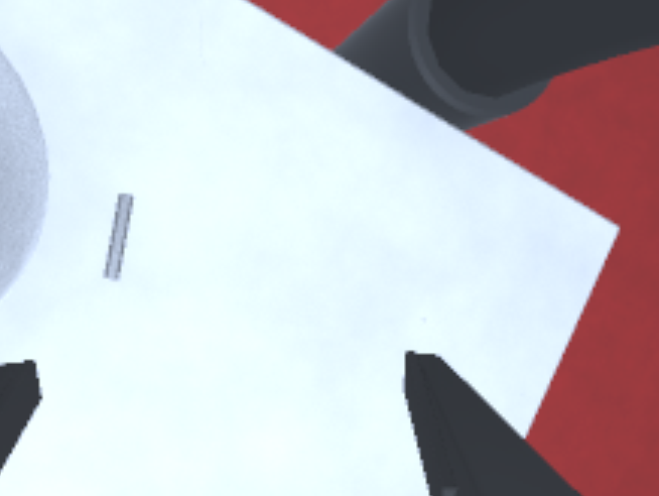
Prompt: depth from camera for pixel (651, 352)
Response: 1486 millimeters

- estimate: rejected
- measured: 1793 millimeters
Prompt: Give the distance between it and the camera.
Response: 1793 millimeters

